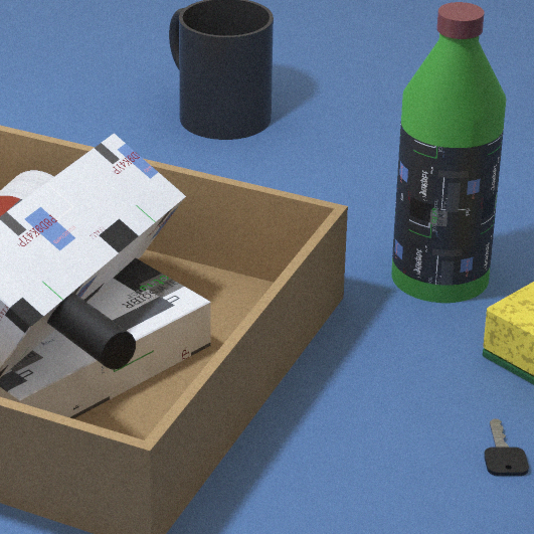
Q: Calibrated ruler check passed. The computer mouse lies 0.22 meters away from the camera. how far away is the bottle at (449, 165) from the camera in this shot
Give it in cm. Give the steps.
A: Real size ~ 6.7 cm
Opposite edges: (399, 147), (500, 157)
Size in pixels = sqrt((500 - 399)**2 + (157 - 147)**2) = 101 px
Focal length ~ 1850 px
Depth = focal length * real size / size in pixels = 1850 * 6.7 / 101 = 122.7 cm
